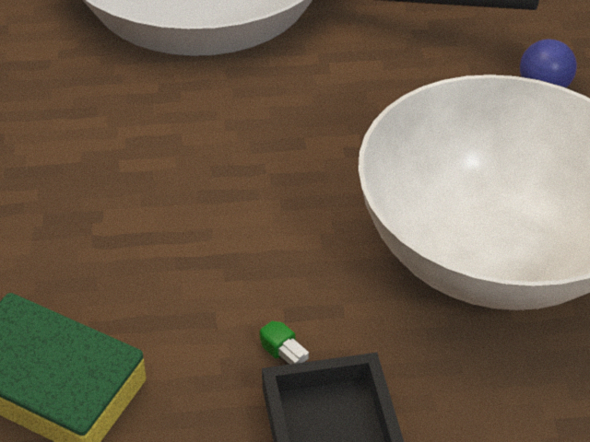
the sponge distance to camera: 67.8 cm
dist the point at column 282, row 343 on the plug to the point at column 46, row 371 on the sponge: 14.5 cm
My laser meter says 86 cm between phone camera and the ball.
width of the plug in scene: 2 cm
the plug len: 3.3 cm
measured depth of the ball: 86 cm
